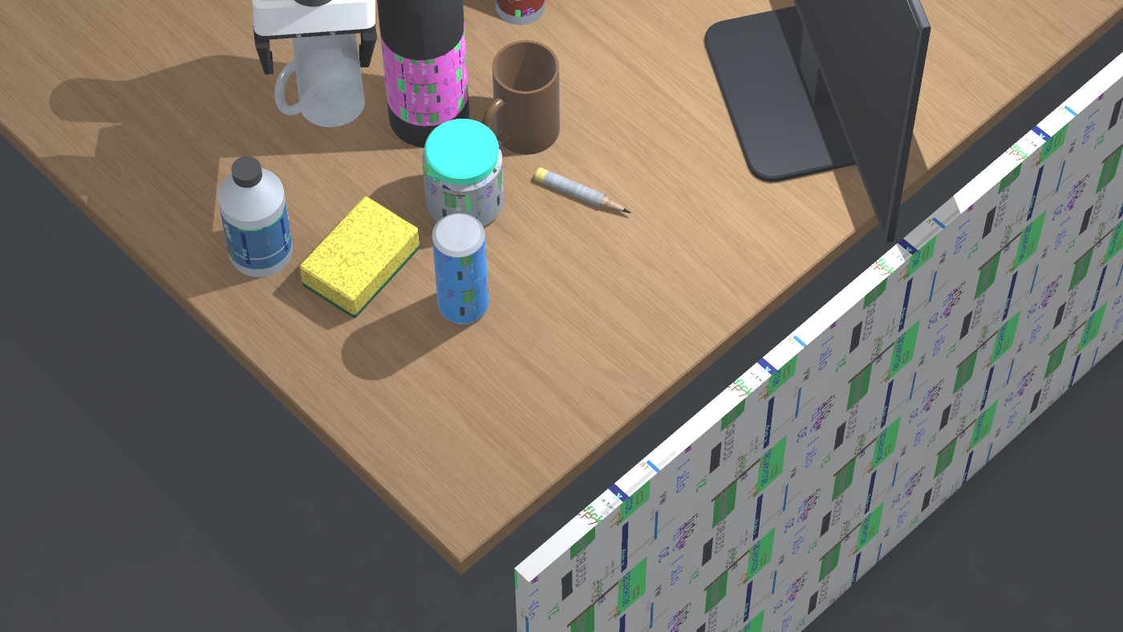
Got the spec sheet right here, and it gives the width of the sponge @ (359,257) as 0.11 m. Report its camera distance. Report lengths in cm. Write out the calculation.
Physical size = 11.0 cm (as stated)
Edges: (331, 231), (388, 282)
Size in pixels = sqrt((388 - 331)^2 + (282 - 231)^2) = 76 px
Focal length: about 2740 px
Depth = focal length * physical size / size in pixels = 2740 * 11.0 / 76 = 396.6 cm
